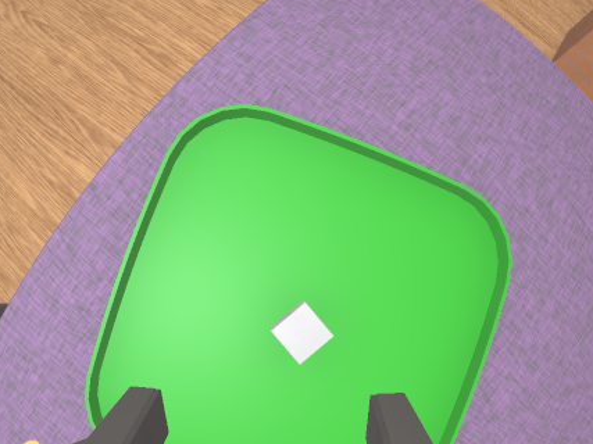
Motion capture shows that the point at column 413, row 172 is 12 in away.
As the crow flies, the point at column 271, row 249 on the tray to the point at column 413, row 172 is 5 in.
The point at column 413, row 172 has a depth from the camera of 12 in.
